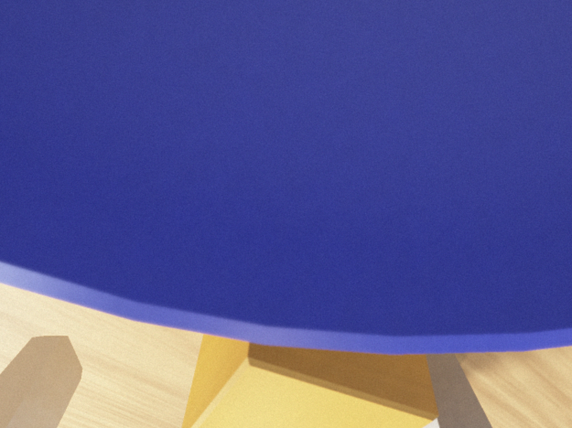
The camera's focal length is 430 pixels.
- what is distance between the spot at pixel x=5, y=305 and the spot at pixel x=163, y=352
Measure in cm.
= 4.2
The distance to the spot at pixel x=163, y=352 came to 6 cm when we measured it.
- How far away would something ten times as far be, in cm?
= 60
